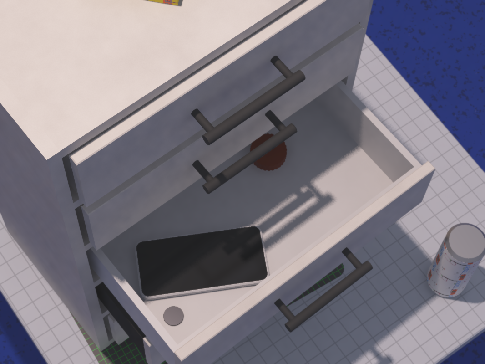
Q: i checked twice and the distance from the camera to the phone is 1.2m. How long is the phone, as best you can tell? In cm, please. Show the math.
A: Depth ≈ 120.0 cm (from the question)
Edges: (137, 271), (265, 253)
Size in the image = √((265 - 137)² + (271 - 253)²) = 129 px
Focal length ≈ 1110 px
Physical size = depth · size in the image / focal length = 120.0 · 129 / 1110 = 13.9 cm
